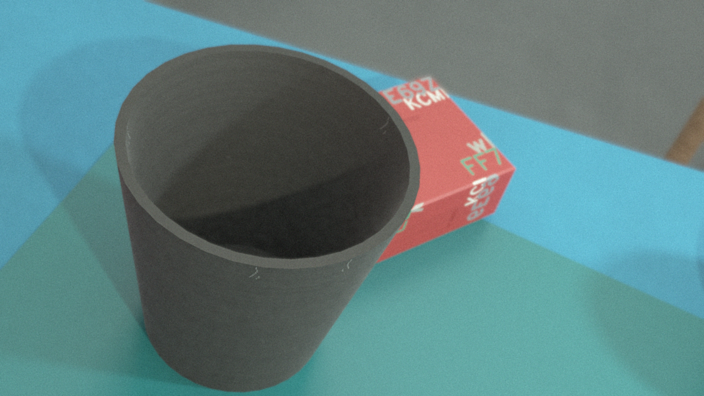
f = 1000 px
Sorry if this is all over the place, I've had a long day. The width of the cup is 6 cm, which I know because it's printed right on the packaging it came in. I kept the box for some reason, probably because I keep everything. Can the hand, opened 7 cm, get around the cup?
Yes

